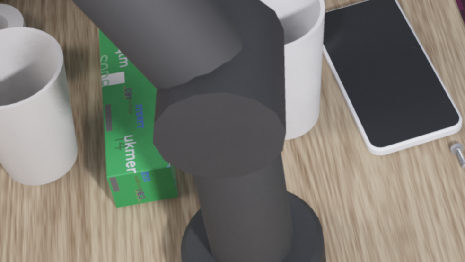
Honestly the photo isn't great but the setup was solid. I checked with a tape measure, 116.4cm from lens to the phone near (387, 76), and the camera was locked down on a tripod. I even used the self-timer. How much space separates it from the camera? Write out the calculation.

Distance ≈ 116.4 cm (your figure)
There's nothing to calculate: the depth is 116.4 cm.
